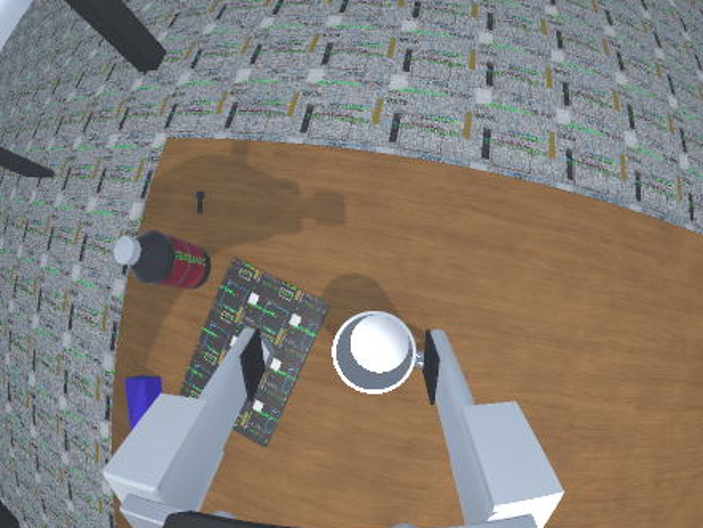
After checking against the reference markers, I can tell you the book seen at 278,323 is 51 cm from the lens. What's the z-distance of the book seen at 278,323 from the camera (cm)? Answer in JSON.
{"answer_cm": 51}
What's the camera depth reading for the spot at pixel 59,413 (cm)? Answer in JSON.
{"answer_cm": 146.3}
